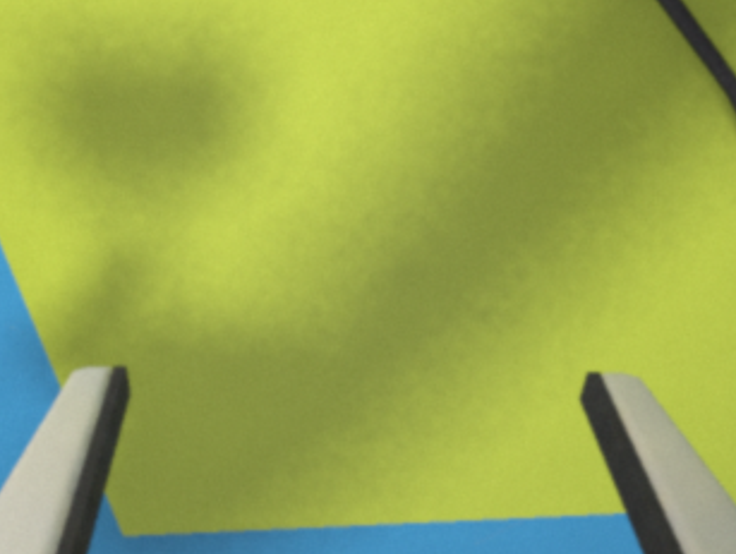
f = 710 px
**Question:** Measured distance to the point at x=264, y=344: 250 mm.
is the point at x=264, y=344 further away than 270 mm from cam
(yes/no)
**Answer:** no

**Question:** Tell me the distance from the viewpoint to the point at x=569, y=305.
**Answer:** approximately 244 mm

